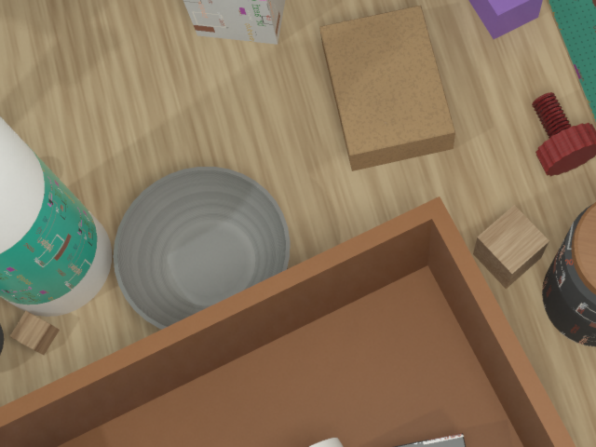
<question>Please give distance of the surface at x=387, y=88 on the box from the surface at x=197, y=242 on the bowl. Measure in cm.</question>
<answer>18.6 cm.</answer>
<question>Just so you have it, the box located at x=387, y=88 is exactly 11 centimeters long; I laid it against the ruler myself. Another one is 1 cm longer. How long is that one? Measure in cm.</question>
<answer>12 cm.</answer>
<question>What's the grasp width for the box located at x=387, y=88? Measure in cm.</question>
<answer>7.8 cm.</answer>
